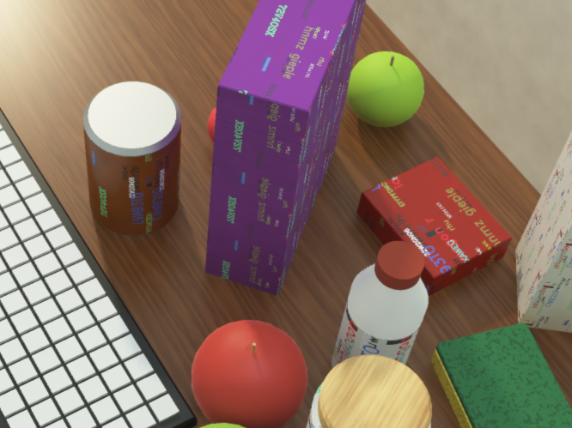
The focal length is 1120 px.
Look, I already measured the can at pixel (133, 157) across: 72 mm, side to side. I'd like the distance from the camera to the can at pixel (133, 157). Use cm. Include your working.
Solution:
Actual size = 7.2 cm (your figure)
Endpoints: (86, 158), (179, 158)
Size in the image = 179 - 86 = 93 px
Distance from the camera = focal length · actual size / size in the image = 1120 · 7.2 / 93 = 86.7 cm
